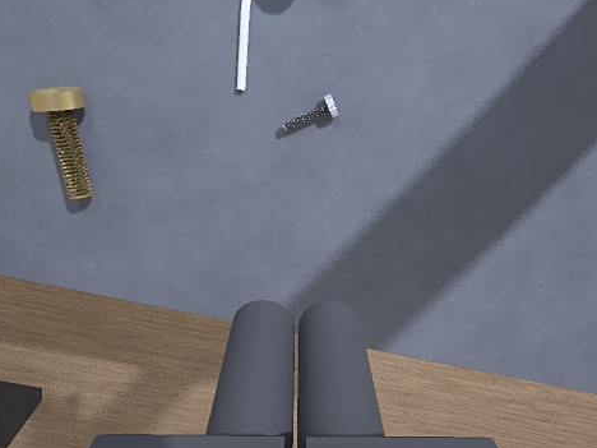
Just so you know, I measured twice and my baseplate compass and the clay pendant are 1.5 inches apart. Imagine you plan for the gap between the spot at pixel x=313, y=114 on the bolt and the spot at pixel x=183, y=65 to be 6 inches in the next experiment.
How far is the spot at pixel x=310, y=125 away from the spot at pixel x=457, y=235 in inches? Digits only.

6.7

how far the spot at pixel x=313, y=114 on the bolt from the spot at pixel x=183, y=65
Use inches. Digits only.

4.4

